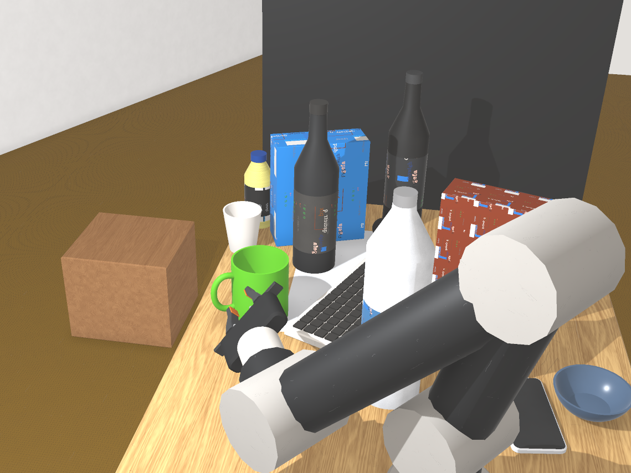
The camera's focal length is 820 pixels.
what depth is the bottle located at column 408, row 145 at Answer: around 59.2 inches
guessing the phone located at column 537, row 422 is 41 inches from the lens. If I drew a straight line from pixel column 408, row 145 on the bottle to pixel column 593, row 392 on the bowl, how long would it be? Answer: around 22 inches
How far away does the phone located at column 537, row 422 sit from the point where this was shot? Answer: around 43.5 inches
